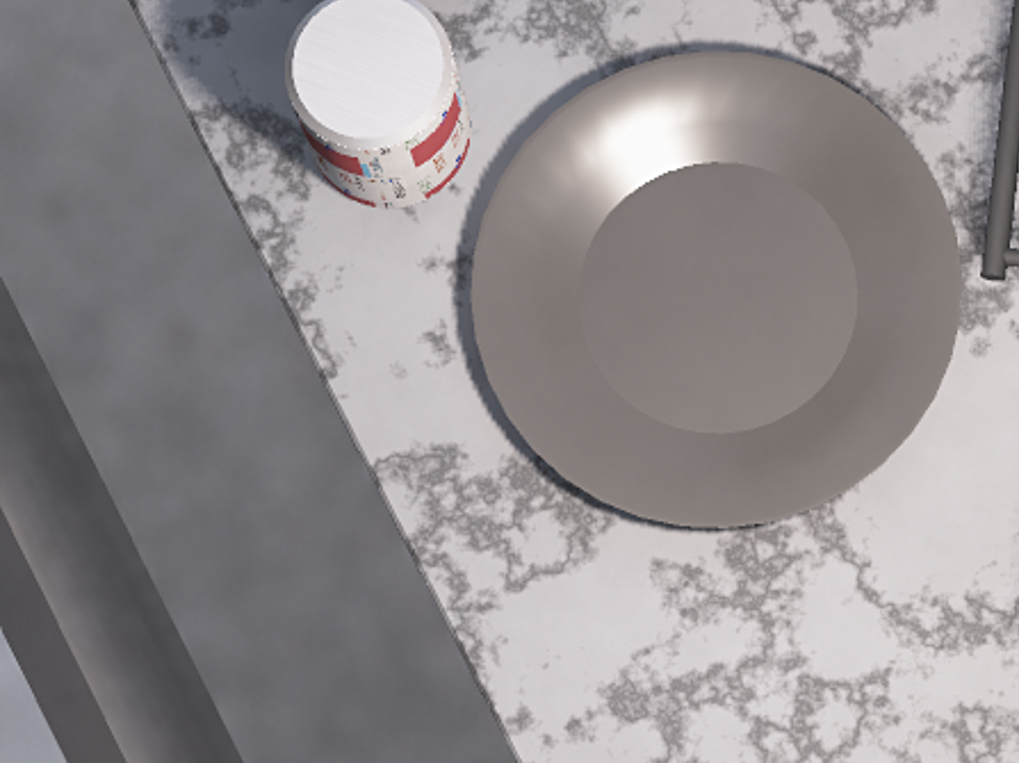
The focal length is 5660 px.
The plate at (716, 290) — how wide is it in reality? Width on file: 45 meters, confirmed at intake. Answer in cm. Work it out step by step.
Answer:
45 meters can't be right, so I'll go by the picture.
Depth ≈ 254.2 cm
Edges: (473, 289), (960, 289)
Apparent size = 960 − 473 = 487 px
True size = depth × apparent size / focal length = 254.2 × 487 / 5660 = 21.9 cm
